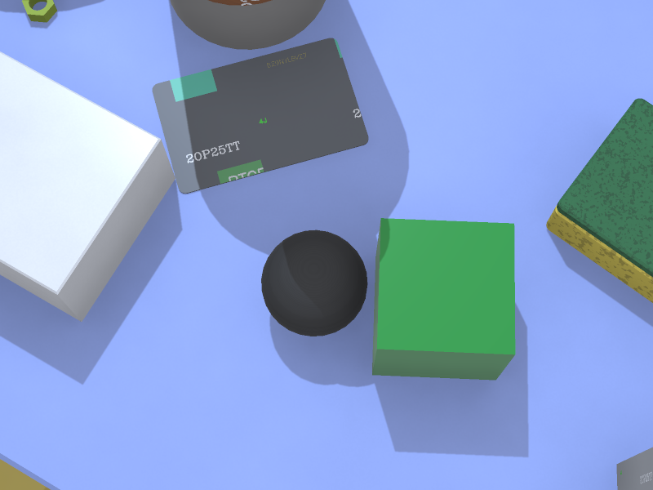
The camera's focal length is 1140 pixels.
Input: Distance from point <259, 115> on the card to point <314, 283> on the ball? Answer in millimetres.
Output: 101
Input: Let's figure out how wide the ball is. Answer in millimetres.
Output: 42
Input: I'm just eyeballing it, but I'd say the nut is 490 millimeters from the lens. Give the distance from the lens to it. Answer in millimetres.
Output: 511
